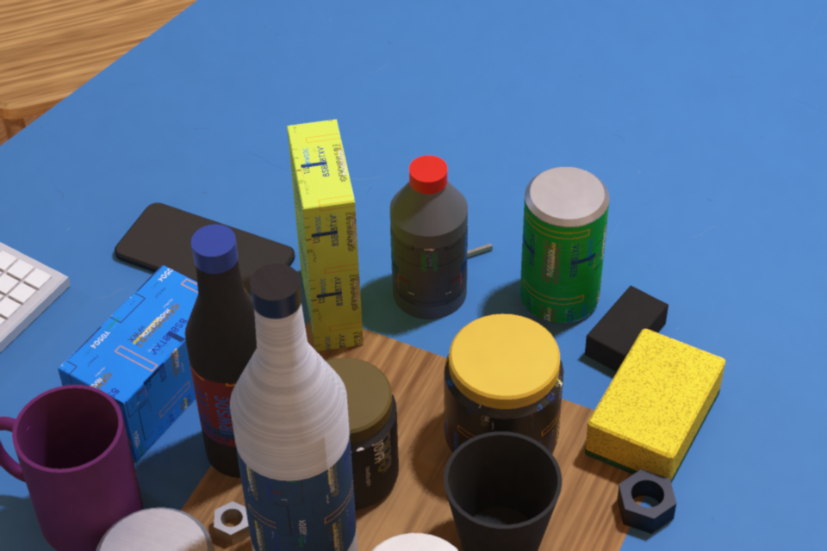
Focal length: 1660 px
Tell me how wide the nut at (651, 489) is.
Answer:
0.04 m
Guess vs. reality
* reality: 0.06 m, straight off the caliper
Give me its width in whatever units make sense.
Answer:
0.06 m
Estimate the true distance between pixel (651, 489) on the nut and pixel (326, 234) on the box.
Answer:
0.43 m
